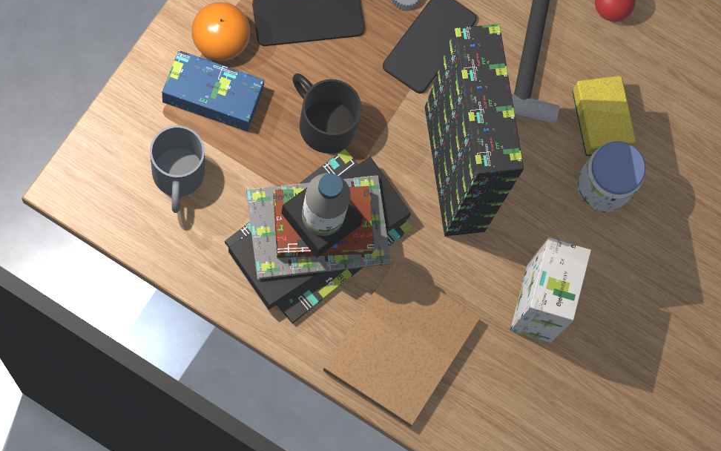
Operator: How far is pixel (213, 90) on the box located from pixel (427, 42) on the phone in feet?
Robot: 1.1
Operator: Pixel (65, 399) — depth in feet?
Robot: 9.2
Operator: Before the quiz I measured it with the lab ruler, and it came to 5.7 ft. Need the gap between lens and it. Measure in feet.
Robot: 5.7
